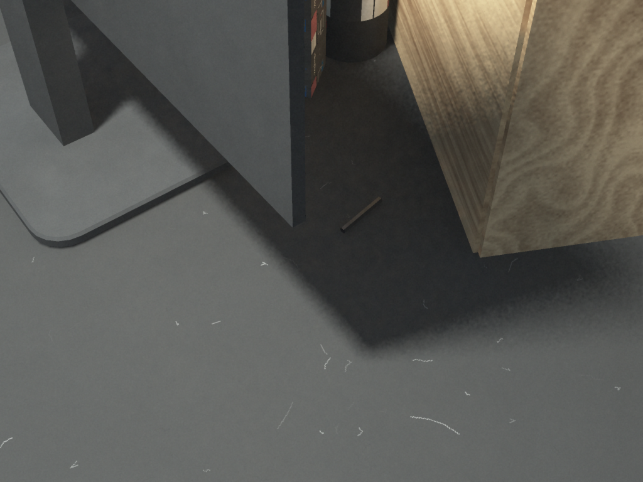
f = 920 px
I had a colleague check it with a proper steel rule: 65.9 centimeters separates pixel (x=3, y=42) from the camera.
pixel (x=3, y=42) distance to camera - 65.9 centimeters.
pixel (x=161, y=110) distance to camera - 60 centimeters.
